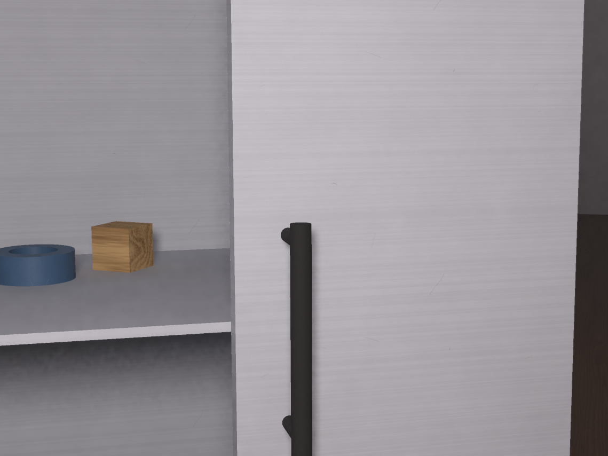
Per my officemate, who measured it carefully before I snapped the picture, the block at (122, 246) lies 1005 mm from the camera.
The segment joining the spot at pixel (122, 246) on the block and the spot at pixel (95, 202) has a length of 122 mm.
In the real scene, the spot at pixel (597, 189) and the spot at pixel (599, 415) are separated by 2897 mm, point to point.
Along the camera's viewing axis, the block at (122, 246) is 1005 mm out.
